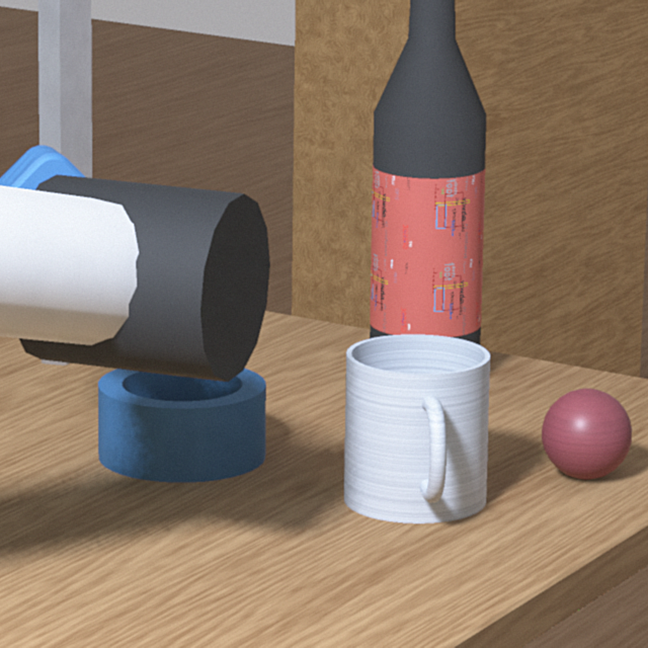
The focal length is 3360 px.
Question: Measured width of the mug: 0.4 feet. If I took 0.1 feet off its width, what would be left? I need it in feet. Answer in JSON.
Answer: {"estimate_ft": 0.3}

